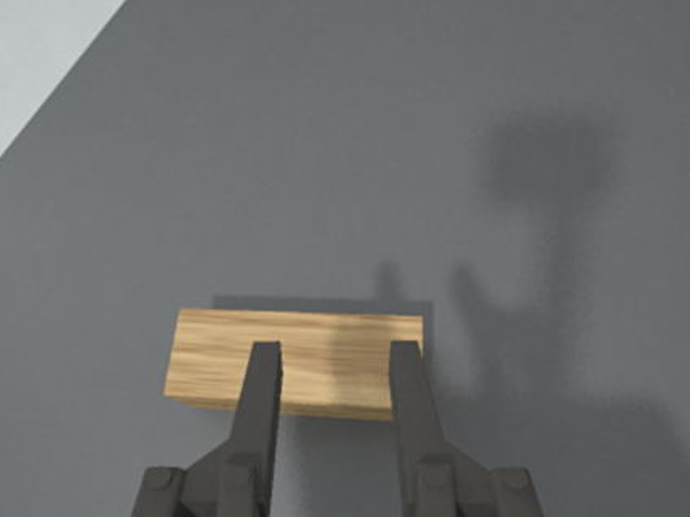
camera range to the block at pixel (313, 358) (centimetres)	27
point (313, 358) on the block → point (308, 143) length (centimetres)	16
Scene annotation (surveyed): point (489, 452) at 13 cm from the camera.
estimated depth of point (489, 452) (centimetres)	13
